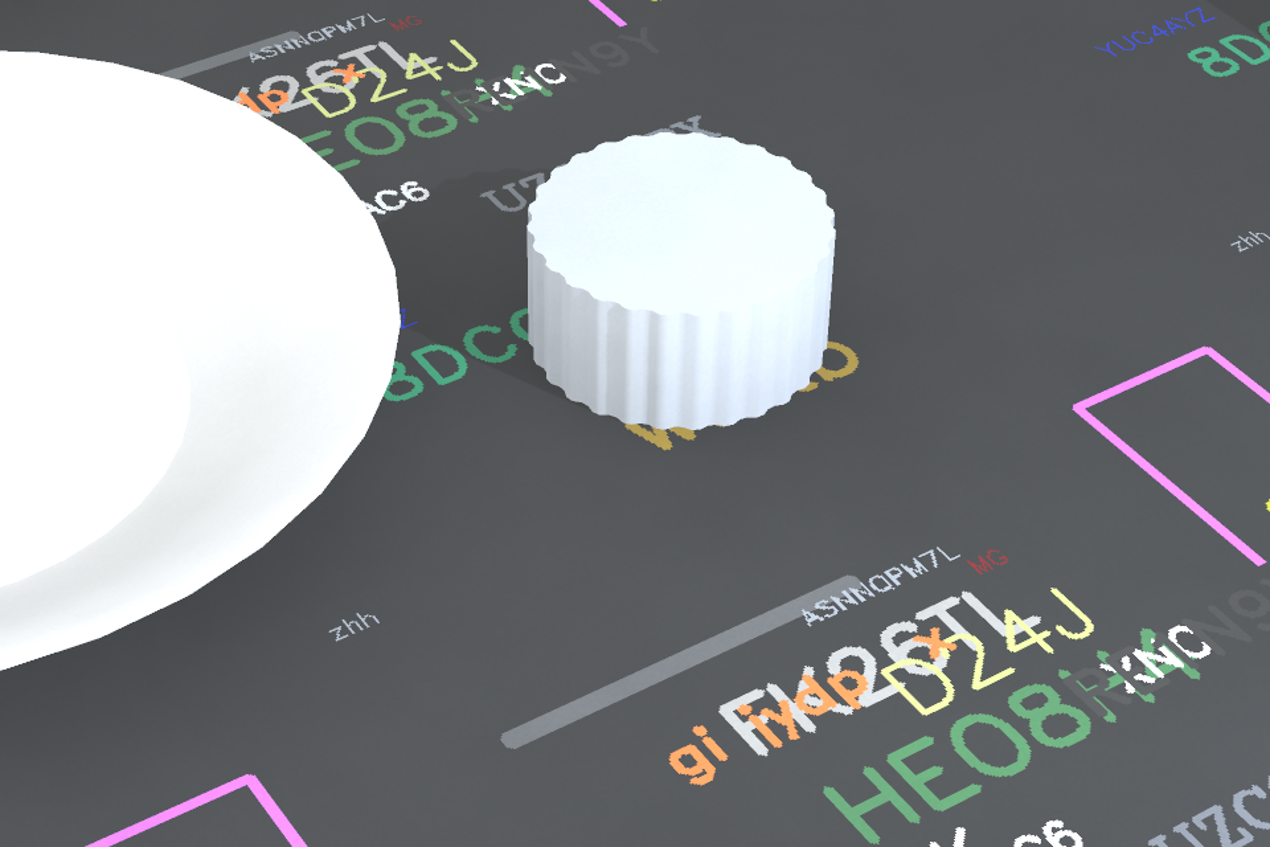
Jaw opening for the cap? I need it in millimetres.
approximately 57 mm
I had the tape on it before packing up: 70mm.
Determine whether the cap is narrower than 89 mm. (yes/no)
yes
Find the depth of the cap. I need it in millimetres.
approximately 638 mm
